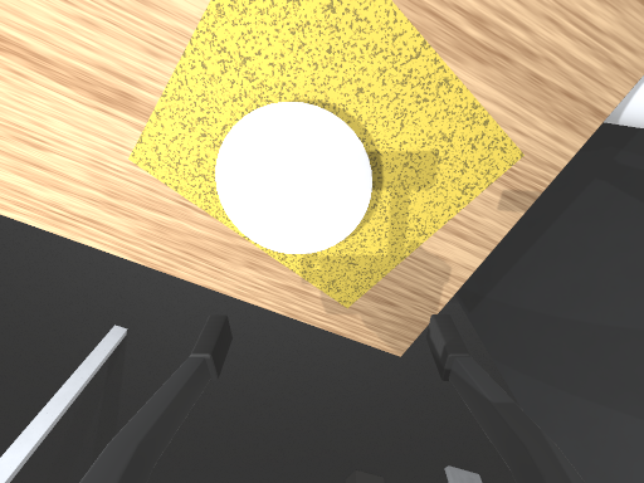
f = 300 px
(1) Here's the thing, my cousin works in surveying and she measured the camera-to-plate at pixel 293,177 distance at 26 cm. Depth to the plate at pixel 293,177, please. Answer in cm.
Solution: 26 cm
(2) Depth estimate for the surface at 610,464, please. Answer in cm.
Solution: around 30.2 cm
